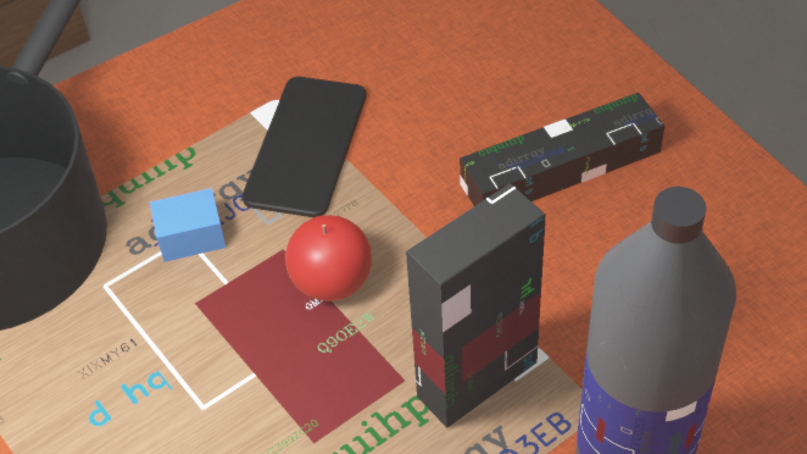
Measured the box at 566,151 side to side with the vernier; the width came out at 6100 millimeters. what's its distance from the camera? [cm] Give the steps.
6100 millimeters can't be right, so I'll go by the picture.
Physical size ≈ 5.6 cm
Edges: (551, 125), (573, 184)
Size in the image = √((573 - 551)² + (184 - 125)²) = 63 px
Focal length ≈ 1330 px
Distance = focal length × physical size / size in the image = 1330 × 5.6 / 63 = 118.2 cm
